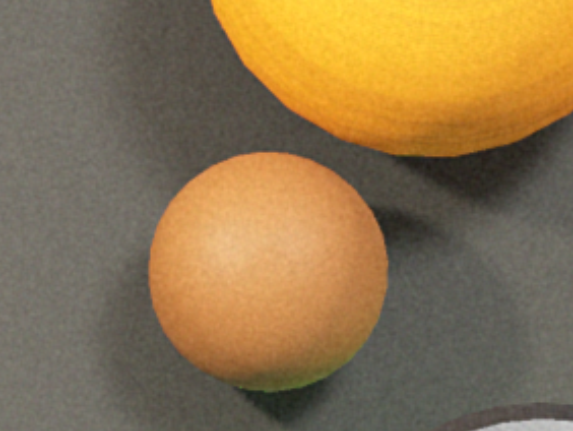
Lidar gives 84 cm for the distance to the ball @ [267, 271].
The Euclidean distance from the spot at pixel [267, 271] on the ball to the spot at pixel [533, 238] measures 7 cm.
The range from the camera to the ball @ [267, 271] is 84 cm.
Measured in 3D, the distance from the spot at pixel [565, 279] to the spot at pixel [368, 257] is 5 cm.
